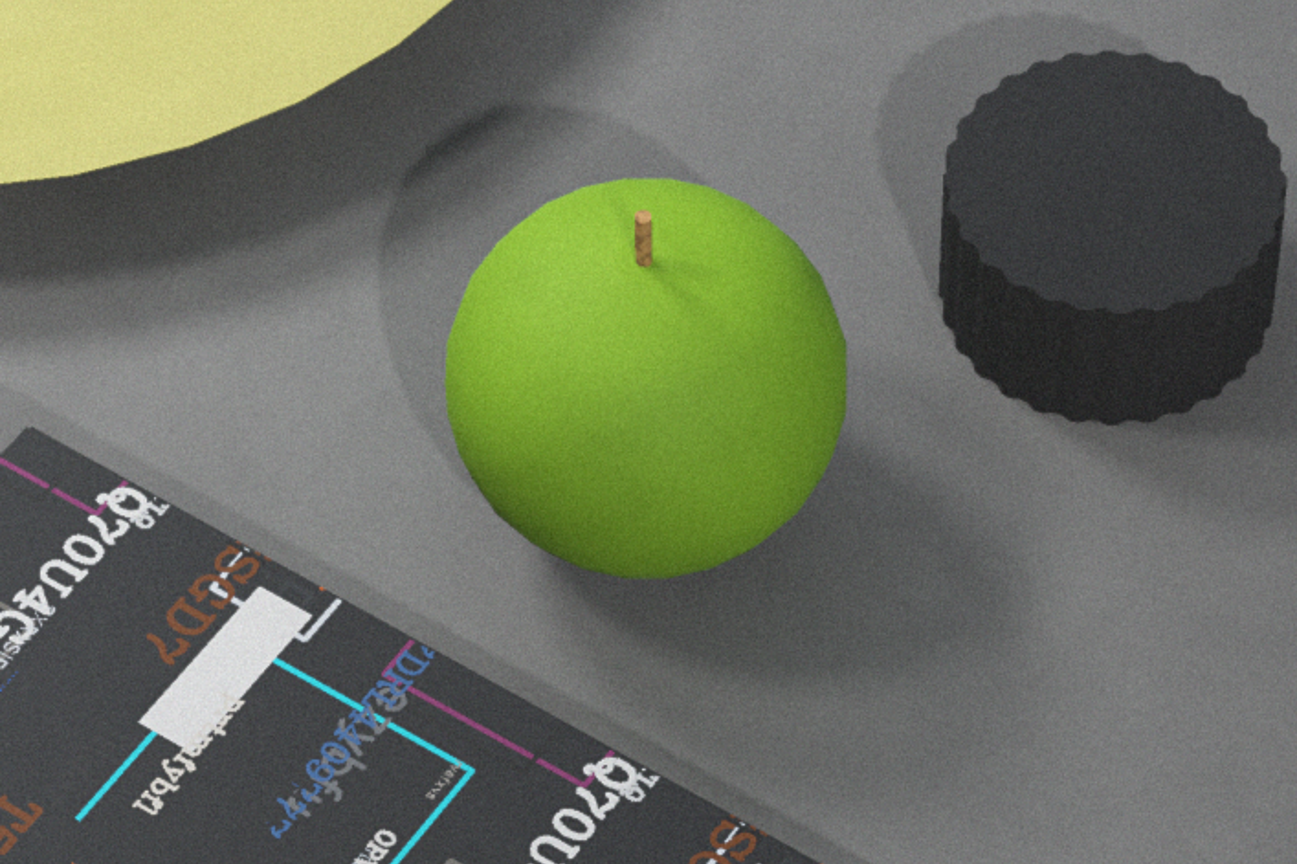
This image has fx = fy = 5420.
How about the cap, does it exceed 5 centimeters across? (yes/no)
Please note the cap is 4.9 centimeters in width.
no
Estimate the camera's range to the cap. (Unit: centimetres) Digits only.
78
